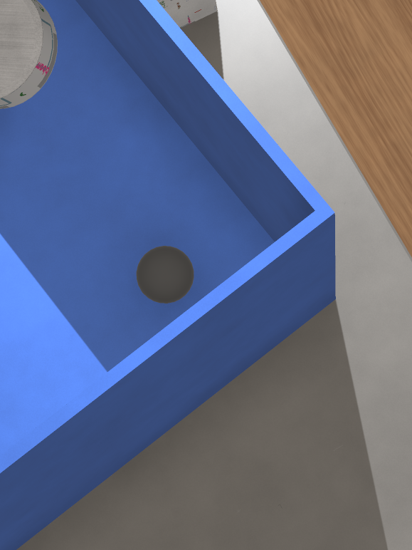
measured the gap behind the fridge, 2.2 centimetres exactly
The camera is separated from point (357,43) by 211.6 centimetres.
